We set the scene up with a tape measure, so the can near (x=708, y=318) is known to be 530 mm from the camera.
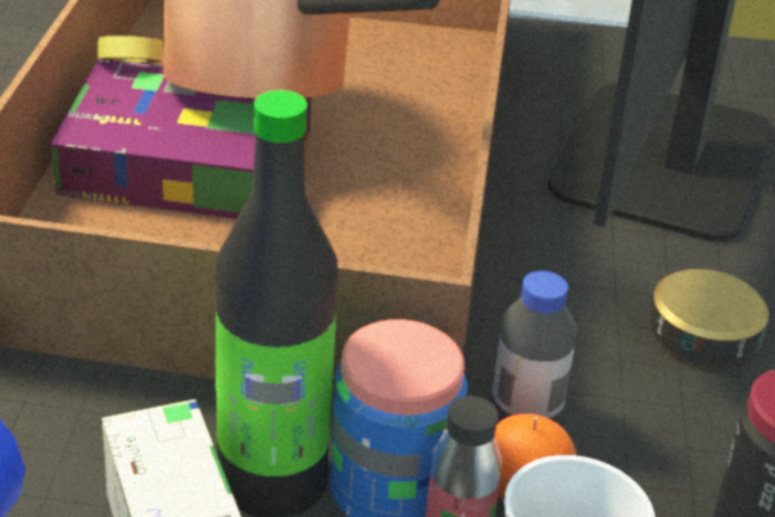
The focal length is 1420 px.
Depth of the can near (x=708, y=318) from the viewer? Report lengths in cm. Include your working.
Distance = 53.0 cm (from the question)
There's nothing to calculate: the depth is 53.0 cm.
